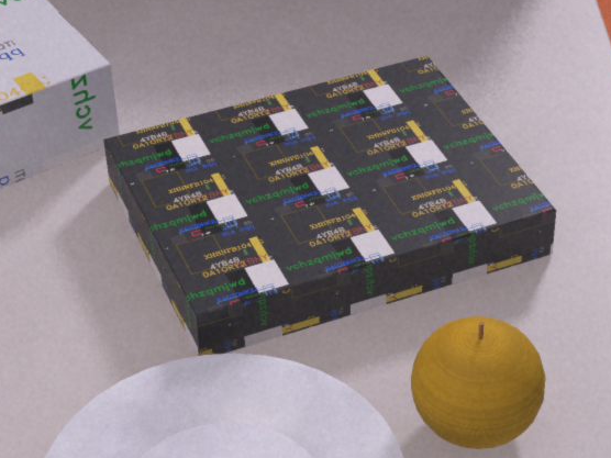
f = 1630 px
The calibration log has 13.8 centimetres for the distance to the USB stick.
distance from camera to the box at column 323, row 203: 95.2 centimetres
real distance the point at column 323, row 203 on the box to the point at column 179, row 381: 14.6 centimetres
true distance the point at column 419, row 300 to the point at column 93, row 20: 37.4 centimetres
